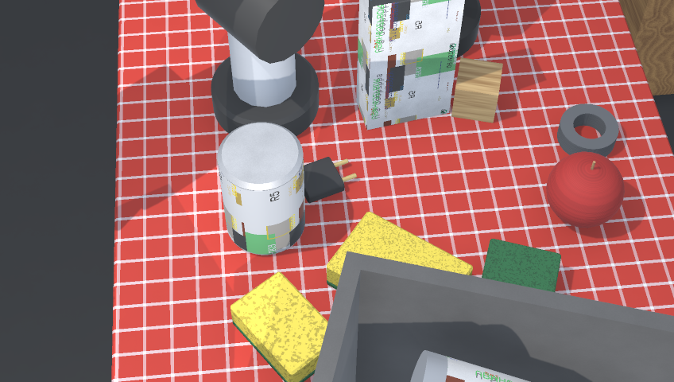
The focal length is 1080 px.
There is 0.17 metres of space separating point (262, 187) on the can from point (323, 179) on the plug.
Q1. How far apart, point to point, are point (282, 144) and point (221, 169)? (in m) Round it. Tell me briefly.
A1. 0.07 metres

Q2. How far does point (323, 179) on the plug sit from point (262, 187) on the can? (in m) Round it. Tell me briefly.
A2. Based on your figure, 0.17 metres.

